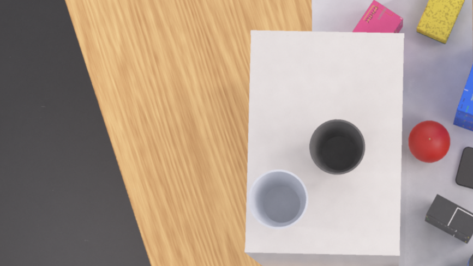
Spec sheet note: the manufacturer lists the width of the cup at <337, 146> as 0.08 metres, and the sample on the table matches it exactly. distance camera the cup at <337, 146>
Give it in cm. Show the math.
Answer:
True size ≈ 8.0 cm (as stated)
Edges: (309, 147), (365, 147)
Size in the image = 365 - 309 = 56 px
Focal length ≈ 1990 px
Distance = focal length · true size / size in the image = 1990 · 8.0 / 56 = 284.3 cm
